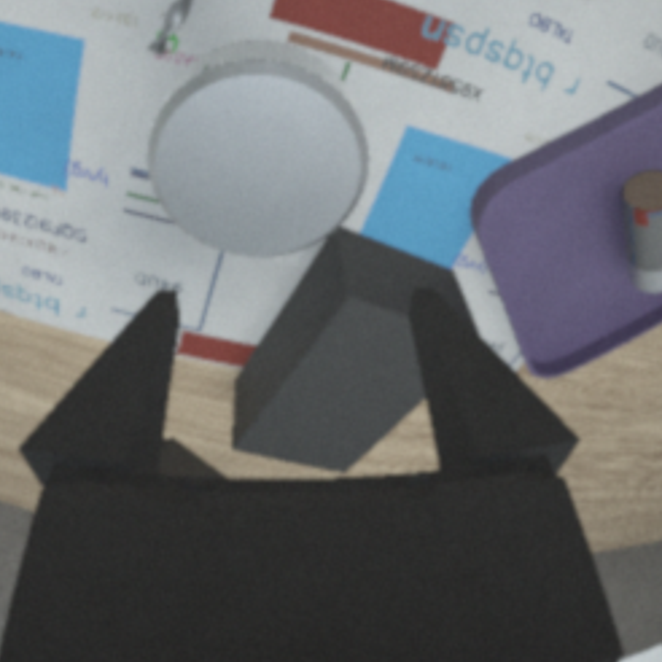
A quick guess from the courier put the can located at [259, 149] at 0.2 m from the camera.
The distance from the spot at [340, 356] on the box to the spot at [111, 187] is 0.129 m.
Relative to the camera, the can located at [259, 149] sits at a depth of 0.182 m.
